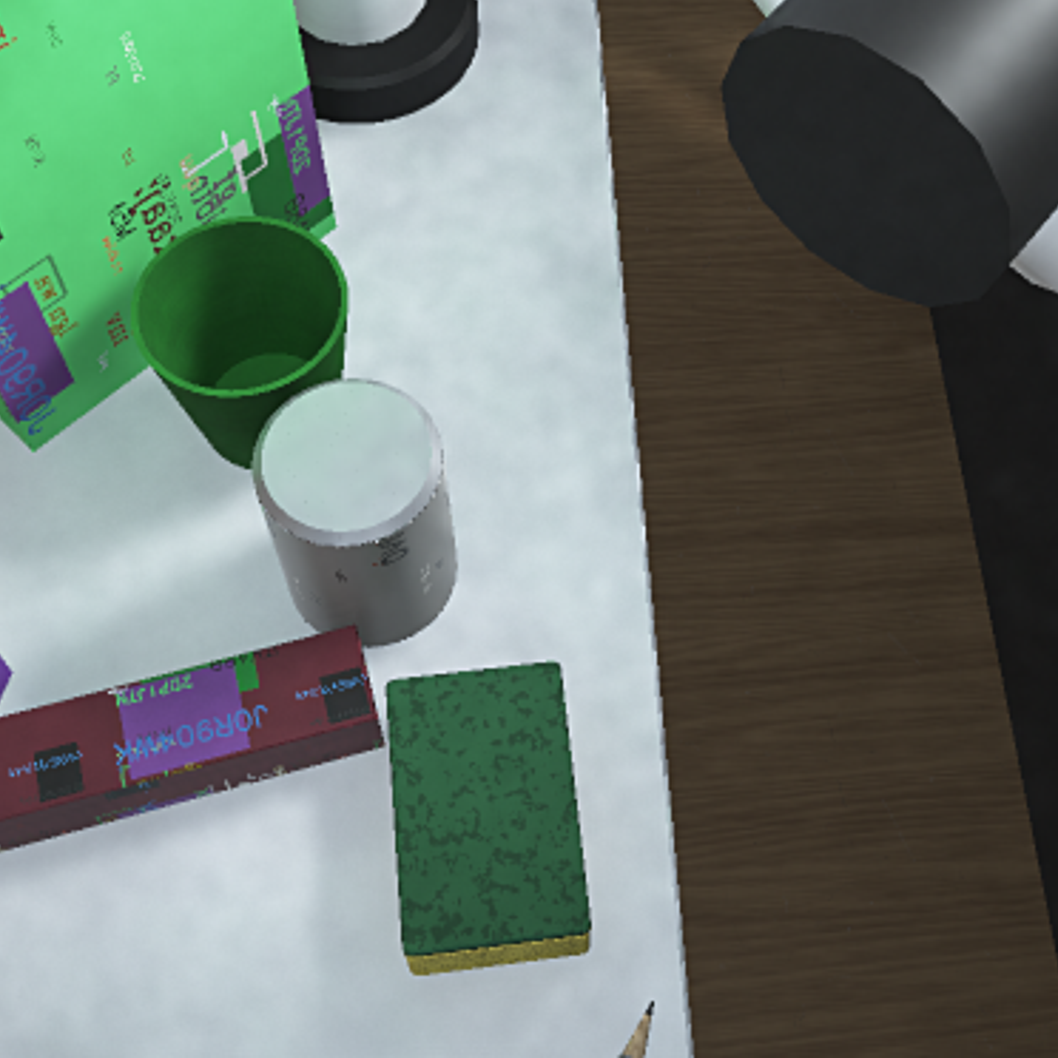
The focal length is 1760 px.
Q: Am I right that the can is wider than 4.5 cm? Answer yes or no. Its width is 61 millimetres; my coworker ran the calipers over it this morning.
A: yes
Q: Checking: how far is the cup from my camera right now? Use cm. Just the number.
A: 72.1
